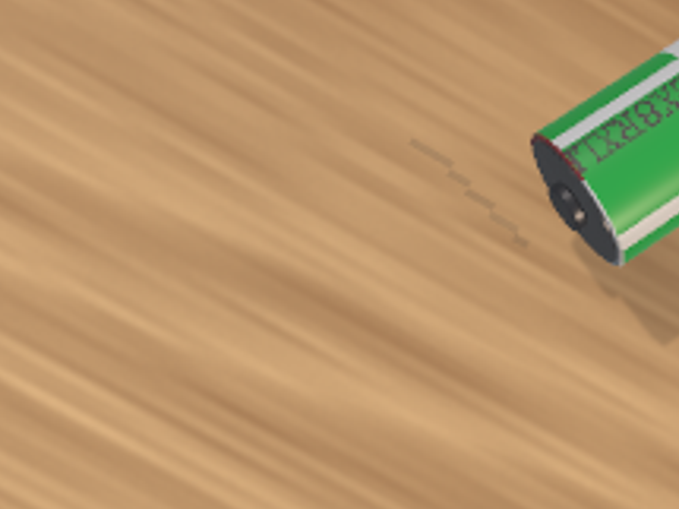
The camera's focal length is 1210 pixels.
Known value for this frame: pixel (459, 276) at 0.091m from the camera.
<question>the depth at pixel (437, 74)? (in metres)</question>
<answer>That's 0.092m.</answer>
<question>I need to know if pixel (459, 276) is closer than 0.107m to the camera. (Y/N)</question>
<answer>Y</answer>
